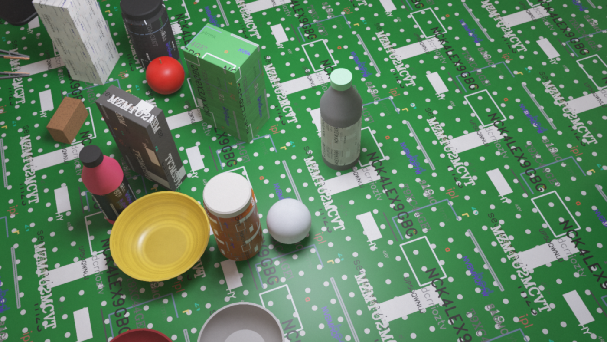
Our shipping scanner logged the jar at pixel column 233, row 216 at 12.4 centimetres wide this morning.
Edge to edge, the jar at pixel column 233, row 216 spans 12.4 centimetres.
